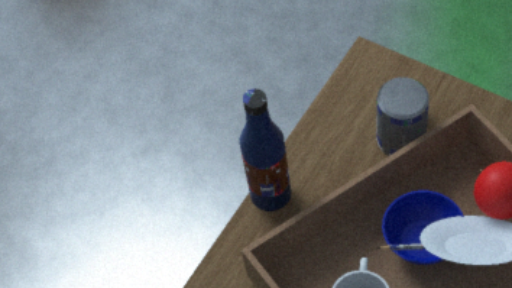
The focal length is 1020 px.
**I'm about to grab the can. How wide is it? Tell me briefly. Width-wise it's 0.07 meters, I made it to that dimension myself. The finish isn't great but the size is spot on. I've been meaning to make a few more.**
0.07 meters

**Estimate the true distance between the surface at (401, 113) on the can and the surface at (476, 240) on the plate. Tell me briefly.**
It comes to 0.21 meters.

